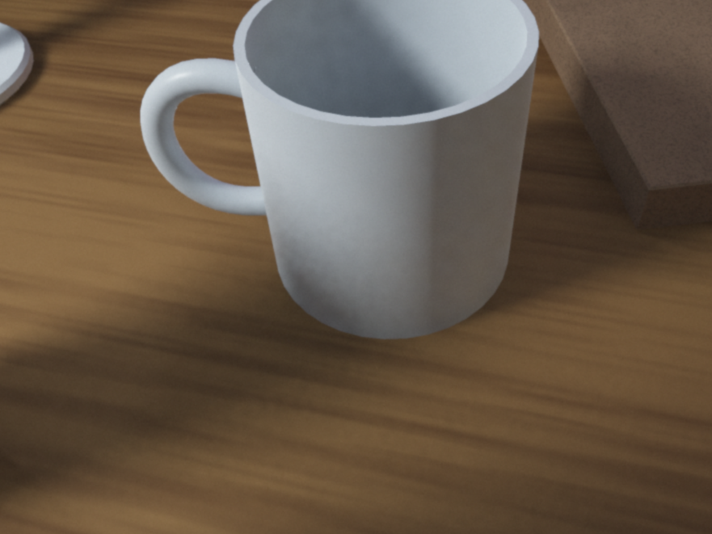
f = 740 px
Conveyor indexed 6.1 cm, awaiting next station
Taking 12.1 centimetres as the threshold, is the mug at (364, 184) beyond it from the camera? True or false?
True
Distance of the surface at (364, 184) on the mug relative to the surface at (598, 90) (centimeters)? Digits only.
14
